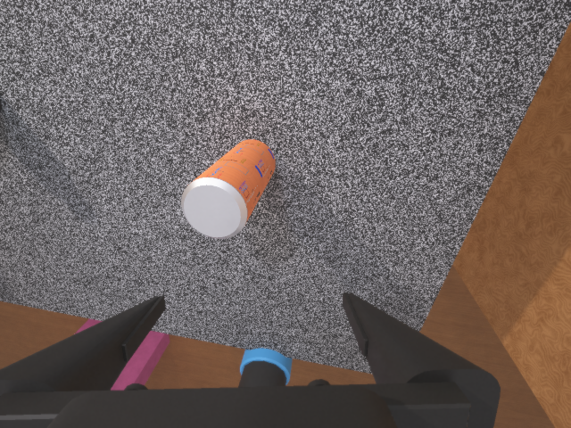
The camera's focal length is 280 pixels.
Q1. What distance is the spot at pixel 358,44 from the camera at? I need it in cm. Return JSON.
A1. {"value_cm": 26.2}

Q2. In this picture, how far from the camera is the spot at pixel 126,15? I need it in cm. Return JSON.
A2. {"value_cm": 27.8}

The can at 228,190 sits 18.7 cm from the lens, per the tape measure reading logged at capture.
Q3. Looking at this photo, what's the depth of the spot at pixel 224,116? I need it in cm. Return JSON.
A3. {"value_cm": 28.7}

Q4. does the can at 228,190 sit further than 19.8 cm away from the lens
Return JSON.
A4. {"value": false}

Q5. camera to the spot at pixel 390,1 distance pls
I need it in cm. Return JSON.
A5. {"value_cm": 22.5}

